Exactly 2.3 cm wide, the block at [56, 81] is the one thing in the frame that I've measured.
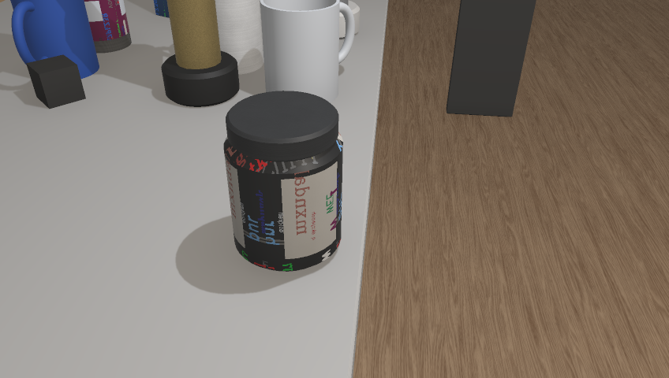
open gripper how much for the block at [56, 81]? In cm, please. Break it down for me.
Real span ~ 2.3 cm (from the question)
There's nothing to calculate: the width is 2.3 cm.
